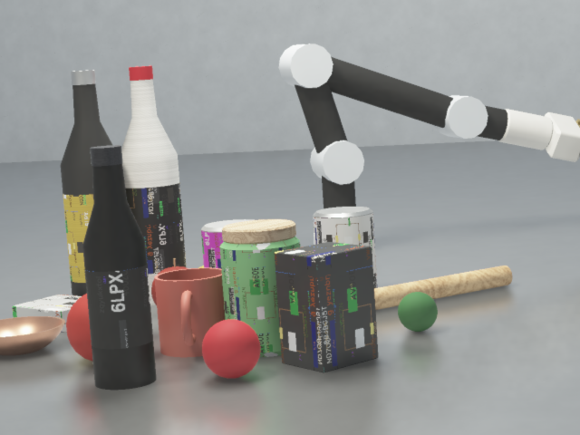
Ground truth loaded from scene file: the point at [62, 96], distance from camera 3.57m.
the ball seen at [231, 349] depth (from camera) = 1.07m.
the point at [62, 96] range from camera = 3.57m.
